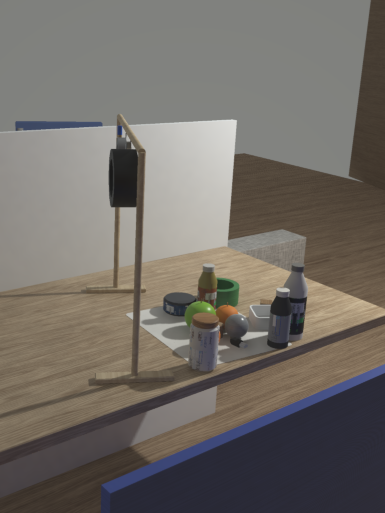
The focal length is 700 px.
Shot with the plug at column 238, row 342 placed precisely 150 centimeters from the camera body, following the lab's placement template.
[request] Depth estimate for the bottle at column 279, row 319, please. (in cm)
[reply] The depth is 149 centimeters.
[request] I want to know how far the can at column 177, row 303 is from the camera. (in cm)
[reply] 164 centimeters.
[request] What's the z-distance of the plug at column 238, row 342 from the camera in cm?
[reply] The answer is 150 centimeters.
